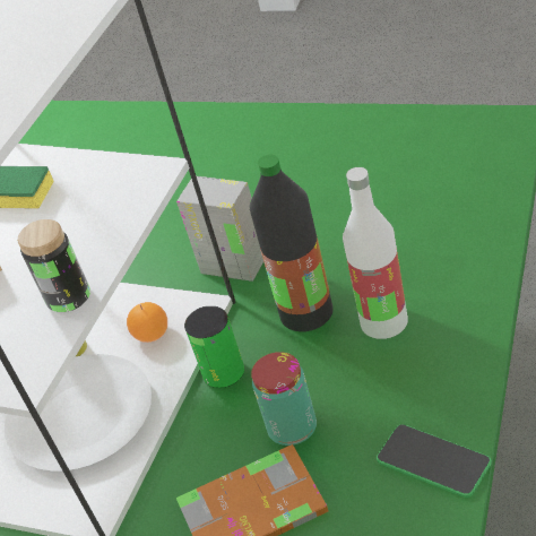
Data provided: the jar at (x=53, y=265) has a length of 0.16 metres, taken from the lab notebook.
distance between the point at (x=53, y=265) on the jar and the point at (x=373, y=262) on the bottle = 0.62 metres.
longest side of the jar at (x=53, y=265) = 0.16 metres.
